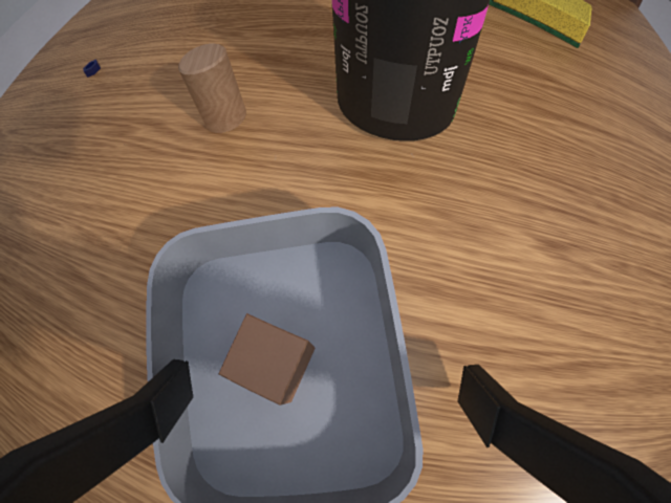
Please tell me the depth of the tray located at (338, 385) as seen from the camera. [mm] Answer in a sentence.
I'd estimate 137mm.
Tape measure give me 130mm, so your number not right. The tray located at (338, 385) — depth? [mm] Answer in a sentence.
That's 130mm.
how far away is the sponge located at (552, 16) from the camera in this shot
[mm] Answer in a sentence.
That's 211mm.
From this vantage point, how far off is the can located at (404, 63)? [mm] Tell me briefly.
125mm.
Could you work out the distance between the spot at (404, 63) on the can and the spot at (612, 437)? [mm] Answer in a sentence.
It comes to 200mm.
